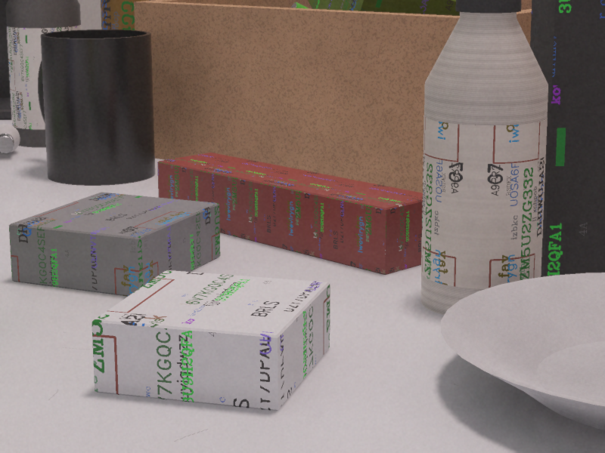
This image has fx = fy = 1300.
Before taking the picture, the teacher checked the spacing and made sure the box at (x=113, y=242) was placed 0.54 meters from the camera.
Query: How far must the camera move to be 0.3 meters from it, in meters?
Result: 0.24 meters
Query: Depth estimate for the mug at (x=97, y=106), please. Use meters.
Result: 0.757 meters
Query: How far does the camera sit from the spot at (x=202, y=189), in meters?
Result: 0.656 meters
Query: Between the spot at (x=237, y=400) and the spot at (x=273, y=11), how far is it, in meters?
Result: 0.398 meters
